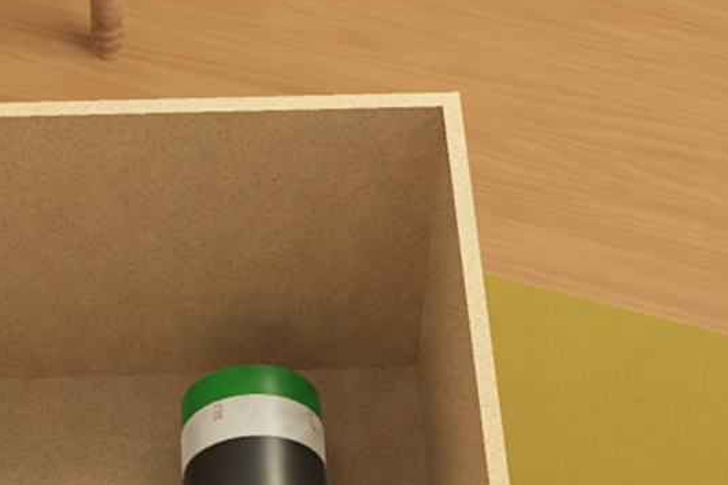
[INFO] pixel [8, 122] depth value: 98.4 cm
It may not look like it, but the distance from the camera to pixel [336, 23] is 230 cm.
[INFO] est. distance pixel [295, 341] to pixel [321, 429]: 6.1 cm
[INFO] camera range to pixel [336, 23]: 230 cm
